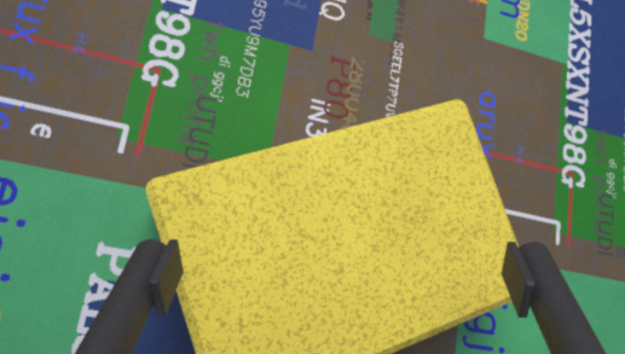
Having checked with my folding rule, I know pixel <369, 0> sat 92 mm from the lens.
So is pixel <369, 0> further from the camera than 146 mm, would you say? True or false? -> False.
